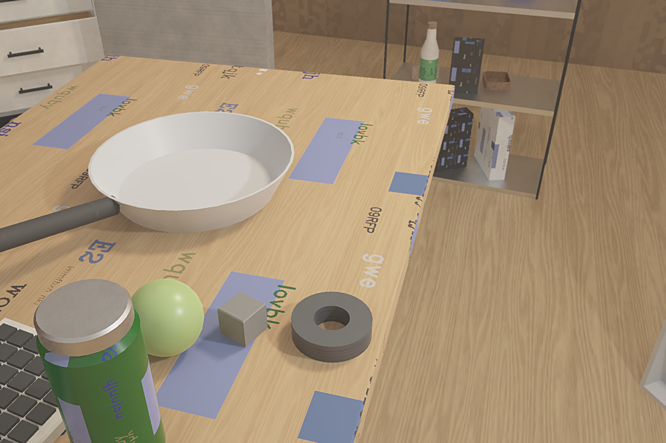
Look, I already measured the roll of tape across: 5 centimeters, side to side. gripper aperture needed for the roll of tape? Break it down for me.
True span = 5.0 cm, as given
Answer: 5.0 cm
